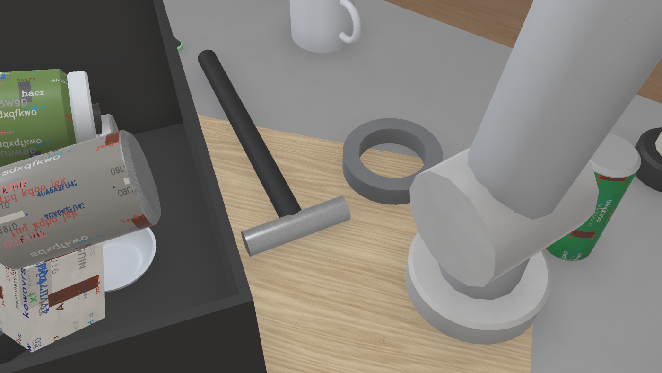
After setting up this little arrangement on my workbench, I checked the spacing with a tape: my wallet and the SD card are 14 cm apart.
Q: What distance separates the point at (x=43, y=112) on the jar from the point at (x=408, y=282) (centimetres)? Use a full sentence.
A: The distance from the point at (x=43, y=112) on the jar to the point at (x=408, y=282) is 34.4 cm.
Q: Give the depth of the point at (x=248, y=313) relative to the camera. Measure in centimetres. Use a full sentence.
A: The camera sees the point at (x=248, y=313) at a depth of 33.5 cm.
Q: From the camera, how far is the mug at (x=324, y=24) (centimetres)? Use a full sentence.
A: The camera is separated from the mug at (x=324, y=24) by 79.6 cm.
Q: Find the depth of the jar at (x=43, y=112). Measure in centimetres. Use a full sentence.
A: Along the camera's viewing axis, the jar at (x=43, y=112) is 44.9 cm out.
